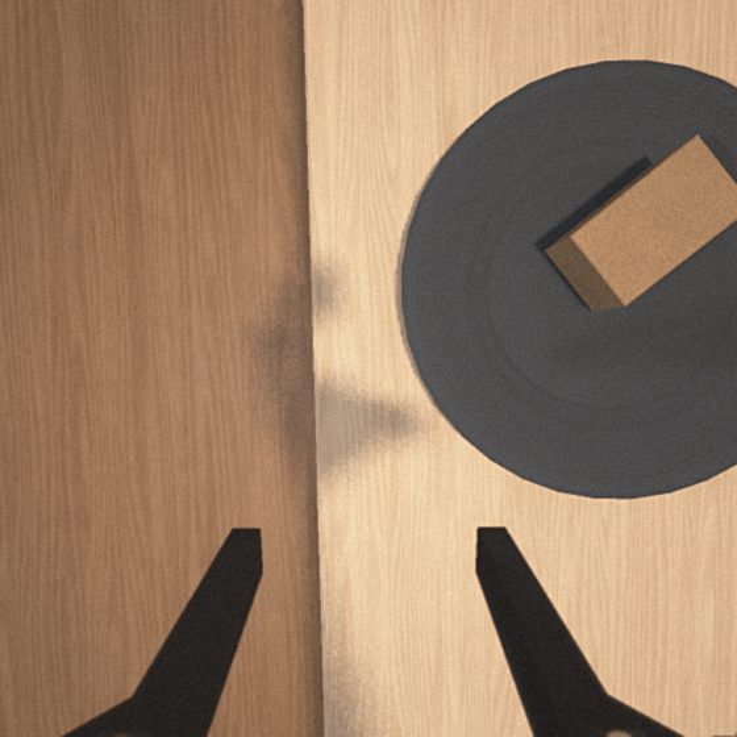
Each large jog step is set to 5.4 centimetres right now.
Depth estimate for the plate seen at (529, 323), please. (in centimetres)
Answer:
25.9 centimetres
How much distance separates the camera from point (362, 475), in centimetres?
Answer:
27.1 centimetres
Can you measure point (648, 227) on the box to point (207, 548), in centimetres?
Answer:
126 centimetres
